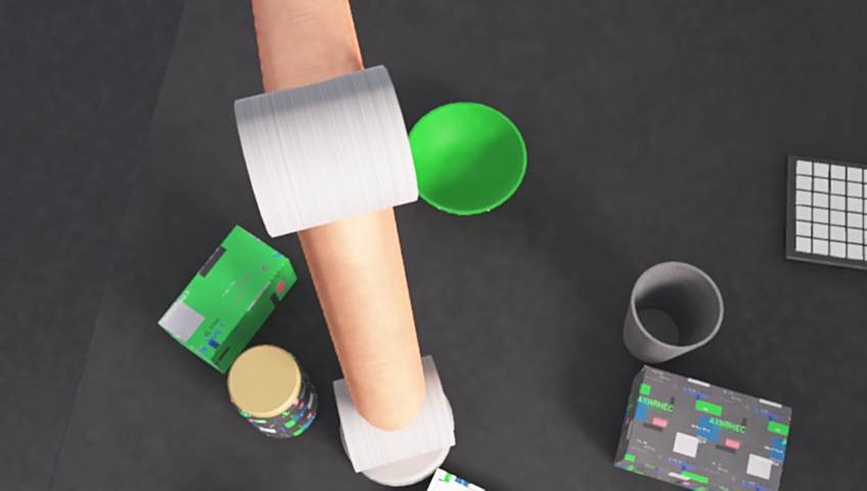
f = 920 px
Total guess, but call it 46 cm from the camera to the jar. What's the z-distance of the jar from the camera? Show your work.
True span ≈ 7.0 cm
Opposite edges: (246, 418), (299, 364)
Span in pixels = √((299 - 246)² + (418 - 364)²) = 76 px
Distance from the camera = focal length · true span / span in pixels = 920 · 7.0 / 76 = 84.7 cm
